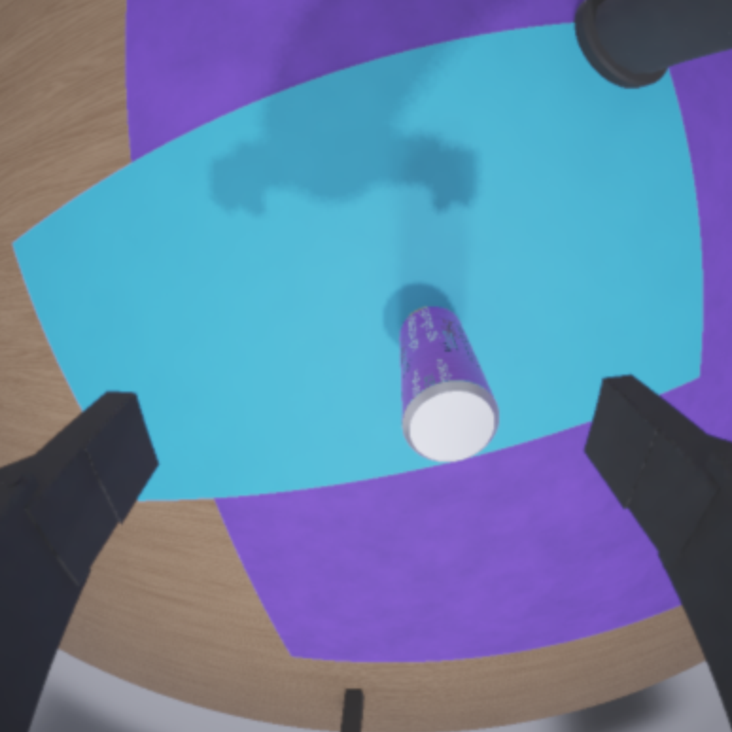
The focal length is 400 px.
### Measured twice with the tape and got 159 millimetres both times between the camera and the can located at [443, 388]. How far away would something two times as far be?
318 millimetres

